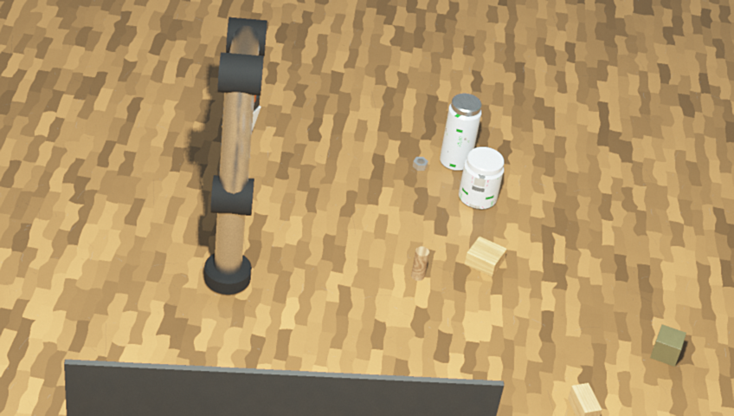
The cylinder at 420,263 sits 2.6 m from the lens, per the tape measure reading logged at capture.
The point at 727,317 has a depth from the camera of 2.65 m.
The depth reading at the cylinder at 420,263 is 2.6 m.
